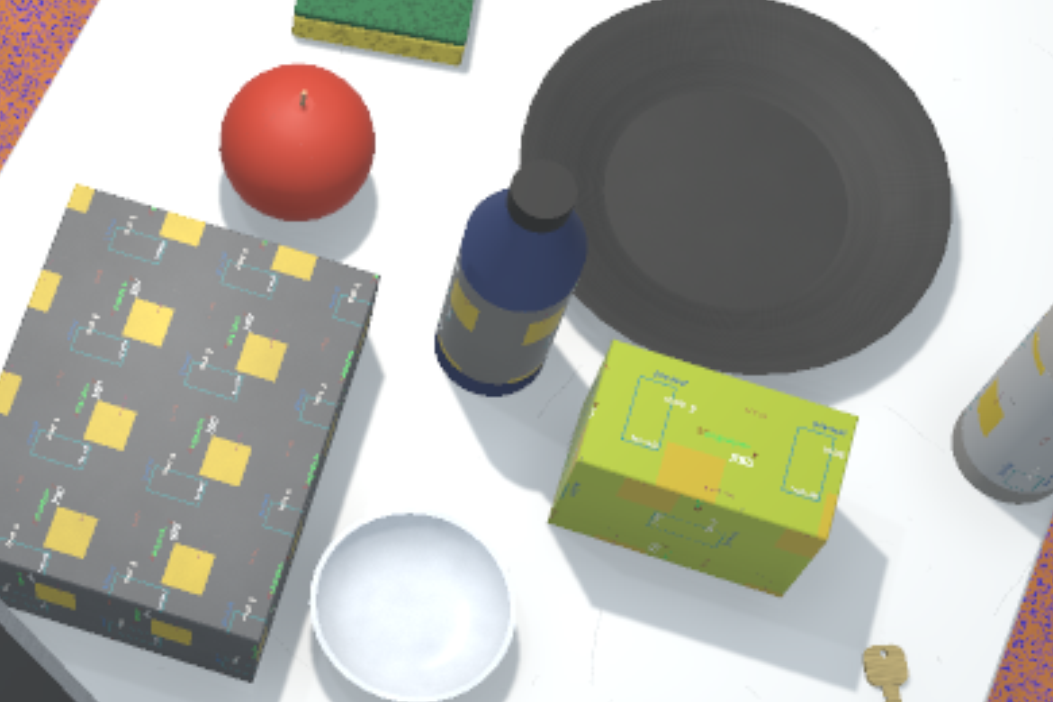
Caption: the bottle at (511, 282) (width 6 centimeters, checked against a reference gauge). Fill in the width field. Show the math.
Physical span = 6.0 cm (from the question)
So the width is 6.0 cm.
